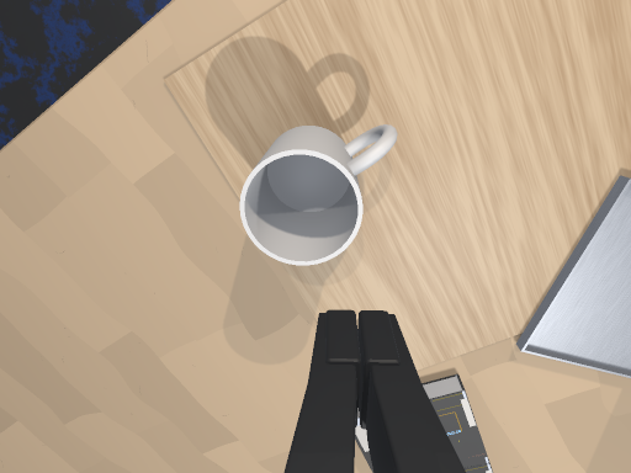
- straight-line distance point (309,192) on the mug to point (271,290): 110 millimeters
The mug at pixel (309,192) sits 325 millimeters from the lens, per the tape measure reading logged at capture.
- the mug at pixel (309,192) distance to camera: 325 millimeters
